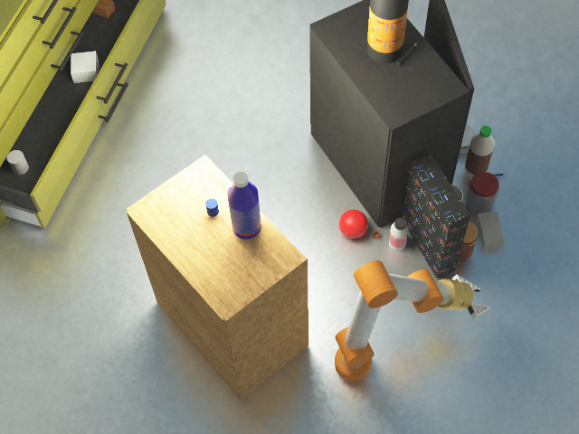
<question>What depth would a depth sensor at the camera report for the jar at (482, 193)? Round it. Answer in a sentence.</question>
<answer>The jar at (482, 193) has a depth from the camera of 2.5 meters.</answer>
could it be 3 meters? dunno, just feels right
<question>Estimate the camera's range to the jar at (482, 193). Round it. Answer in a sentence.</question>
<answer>The distance from the camera to the jar at (482, 193) is 2.5 meters.</answer>
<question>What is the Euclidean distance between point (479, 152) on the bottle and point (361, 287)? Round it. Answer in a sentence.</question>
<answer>Measured in 3D, the distance from point (479, 152) on the bottle to point (361, 287) is 0.7 meters.</answer>
